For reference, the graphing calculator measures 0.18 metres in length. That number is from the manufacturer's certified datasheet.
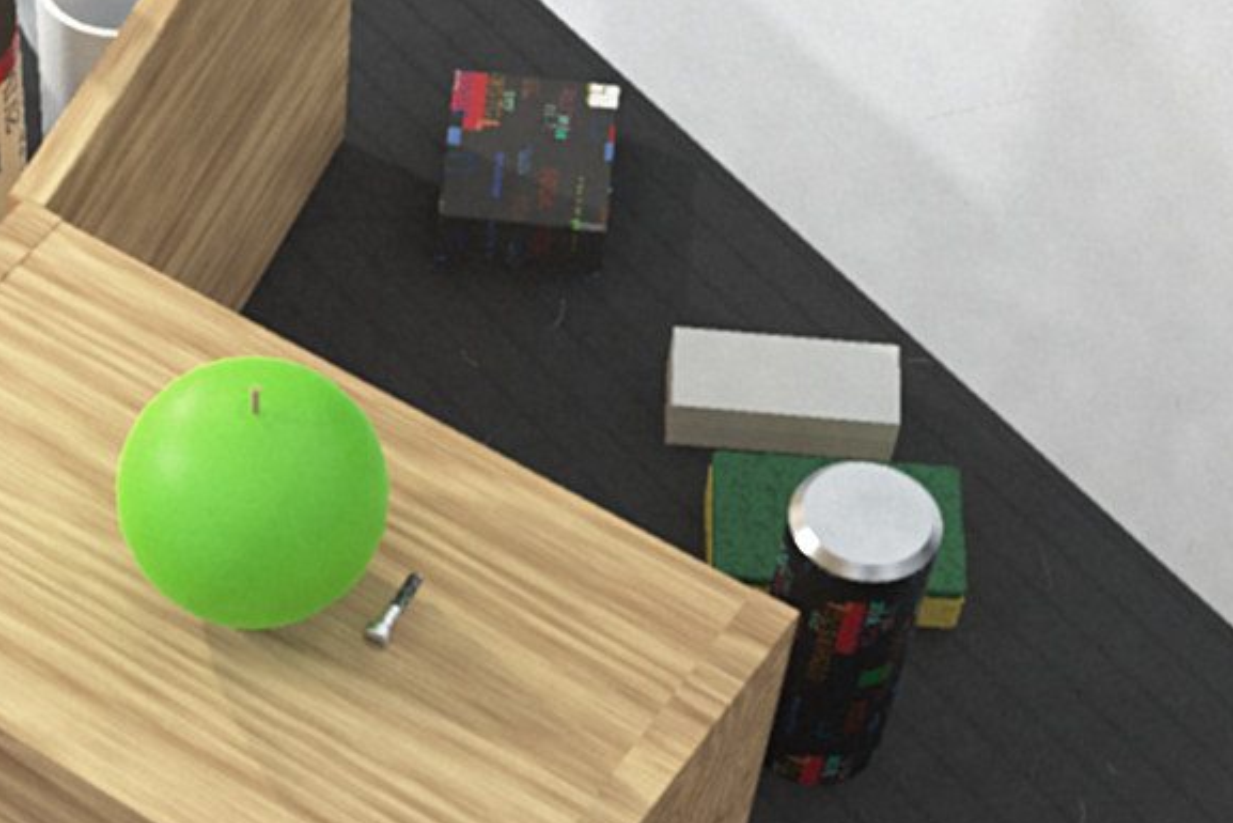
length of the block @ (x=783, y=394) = 0.09 metres
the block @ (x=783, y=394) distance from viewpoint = 1.31 metres
